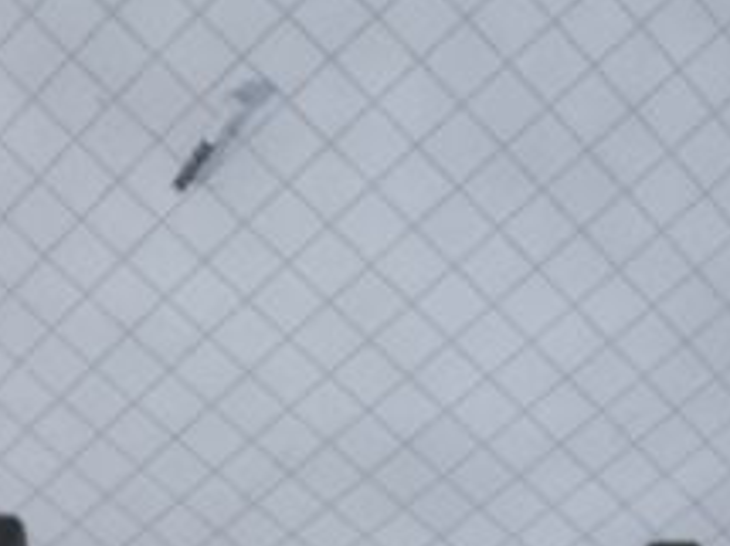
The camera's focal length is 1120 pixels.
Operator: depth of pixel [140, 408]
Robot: ~305 mm.
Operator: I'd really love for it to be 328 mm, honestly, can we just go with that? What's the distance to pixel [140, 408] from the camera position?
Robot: ~305 mm.
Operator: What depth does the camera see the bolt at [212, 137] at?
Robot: ~269 mm.
